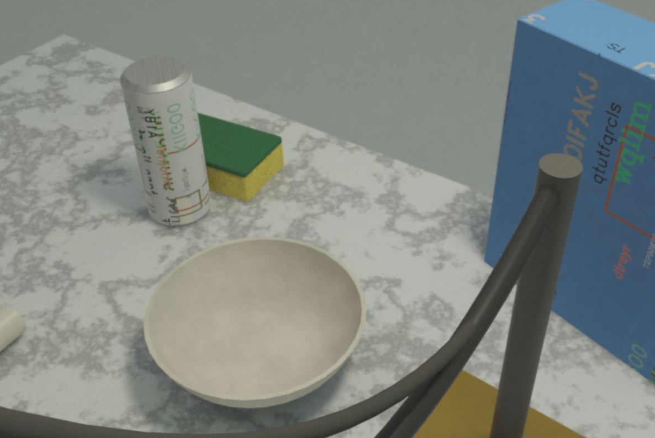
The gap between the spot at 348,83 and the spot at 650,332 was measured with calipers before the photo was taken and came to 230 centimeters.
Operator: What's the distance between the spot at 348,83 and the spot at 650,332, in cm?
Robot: 230 centimetres
